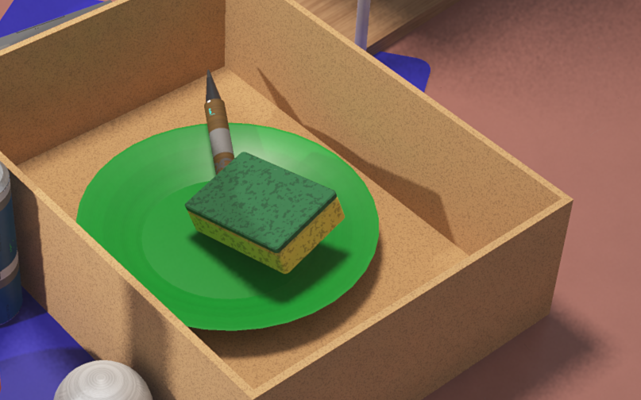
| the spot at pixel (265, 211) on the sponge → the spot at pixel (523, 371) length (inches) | 9 |
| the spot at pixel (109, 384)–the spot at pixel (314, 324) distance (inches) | 8 |
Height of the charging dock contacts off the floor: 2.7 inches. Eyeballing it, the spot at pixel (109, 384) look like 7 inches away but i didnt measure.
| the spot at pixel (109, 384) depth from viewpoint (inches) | 42 |
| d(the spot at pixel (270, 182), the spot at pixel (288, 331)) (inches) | 5 |
